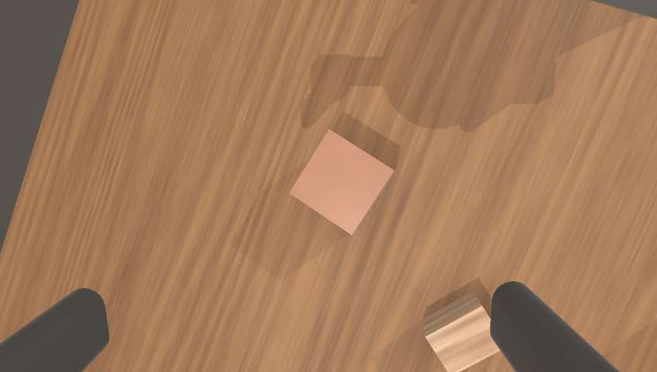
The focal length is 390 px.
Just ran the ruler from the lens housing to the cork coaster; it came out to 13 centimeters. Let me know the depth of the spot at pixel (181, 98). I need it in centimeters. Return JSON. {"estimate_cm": 34.9}
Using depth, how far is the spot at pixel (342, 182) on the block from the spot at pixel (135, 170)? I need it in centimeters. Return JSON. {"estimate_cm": 20.8}
